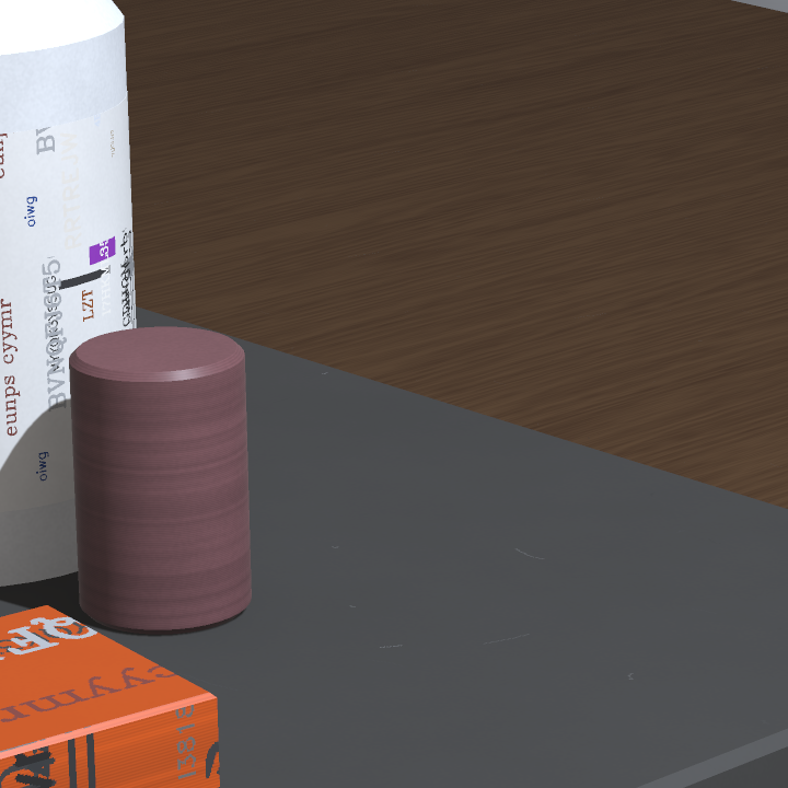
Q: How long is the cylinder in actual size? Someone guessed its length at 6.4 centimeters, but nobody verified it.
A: 5.7 centimeters
